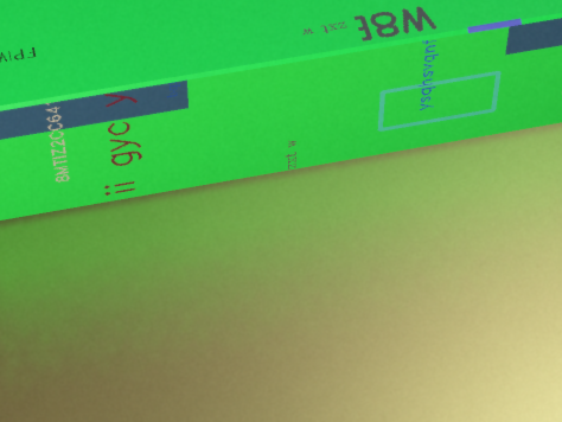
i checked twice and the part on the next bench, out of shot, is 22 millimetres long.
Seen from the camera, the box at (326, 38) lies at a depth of 411 millimetres.
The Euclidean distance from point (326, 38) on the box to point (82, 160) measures 63 millimetres.
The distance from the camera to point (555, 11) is 417 millimetres.
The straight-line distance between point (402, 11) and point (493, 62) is 25 millimetres.
